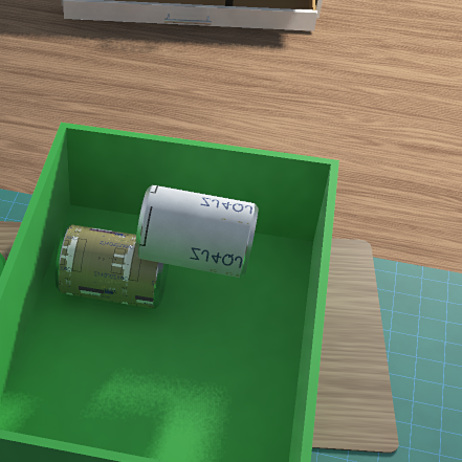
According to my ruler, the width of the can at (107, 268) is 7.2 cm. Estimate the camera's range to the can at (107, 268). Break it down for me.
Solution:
True size ≈ 7.2 cm, as given
Opposite edges: (106, 300), (117, 232)
Size in the image = sqrt((117 - 106)^2 + (300 - 232)^2) = 69 px
Focal length ≈ 960 px
Distance = focal length * true size / size in the image = 960 * 7.2 / 69 = 100.2 cm
